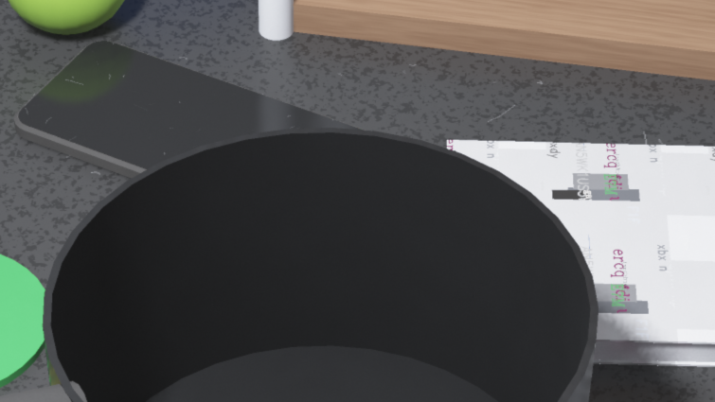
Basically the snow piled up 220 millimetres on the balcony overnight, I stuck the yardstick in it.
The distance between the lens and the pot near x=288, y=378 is 1100 millimetres.
